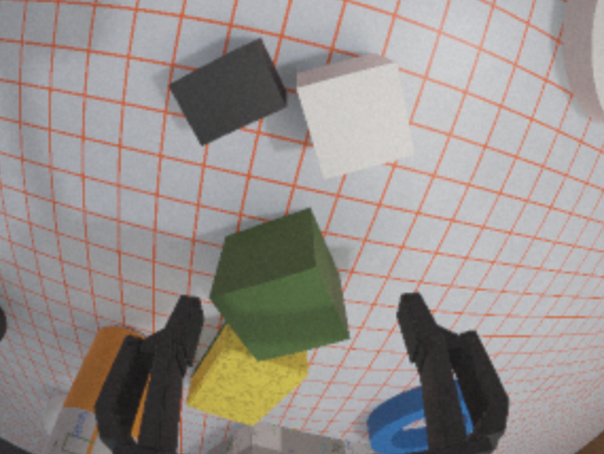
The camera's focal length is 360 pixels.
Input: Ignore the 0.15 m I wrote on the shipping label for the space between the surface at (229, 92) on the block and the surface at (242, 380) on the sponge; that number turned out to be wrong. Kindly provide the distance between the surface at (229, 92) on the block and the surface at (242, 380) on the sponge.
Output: 0.173 m
